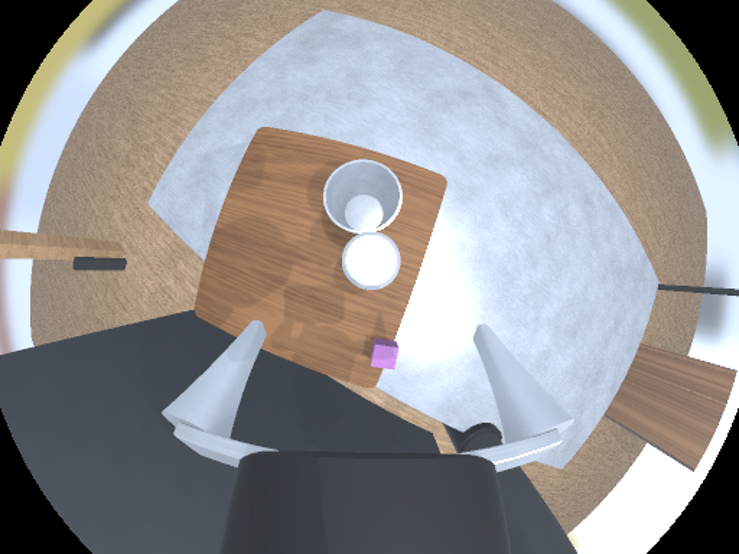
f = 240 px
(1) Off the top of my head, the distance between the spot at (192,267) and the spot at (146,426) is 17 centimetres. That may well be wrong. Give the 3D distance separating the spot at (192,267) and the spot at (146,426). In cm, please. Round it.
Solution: 96 centimetres.
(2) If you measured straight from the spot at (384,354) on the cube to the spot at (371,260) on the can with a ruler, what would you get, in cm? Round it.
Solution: 16 centimetres.
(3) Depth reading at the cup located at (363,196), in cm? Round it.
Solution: 34 centimetres.
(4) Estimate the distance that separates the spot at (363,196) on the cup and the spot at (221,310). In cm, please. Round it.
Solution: 29 centimetres.
